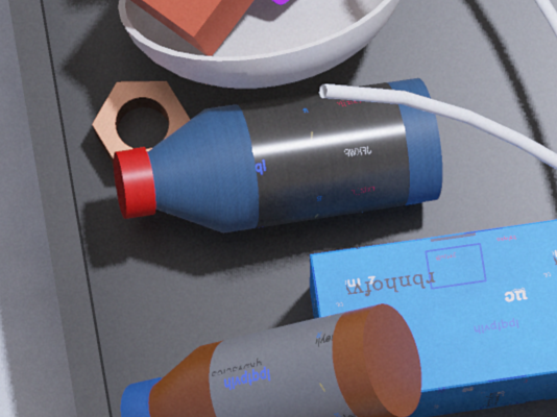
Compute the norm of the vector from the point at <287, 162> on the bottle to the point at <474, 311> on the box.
0.11 m
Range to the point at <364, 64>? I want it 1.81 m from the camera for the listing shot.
1.82 m
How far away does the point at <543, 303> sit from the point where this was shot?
1.72 m
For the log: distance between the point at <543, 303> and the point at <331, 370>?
0.11 m
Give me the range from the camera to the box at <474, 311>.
1.72 m
